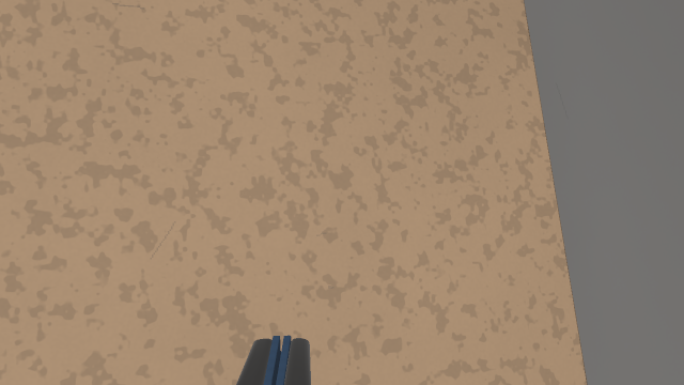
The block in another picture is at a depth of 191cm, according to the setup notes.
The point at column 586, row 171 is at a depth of 18.7cm.
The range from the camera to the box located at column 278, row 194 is 12.6cm.
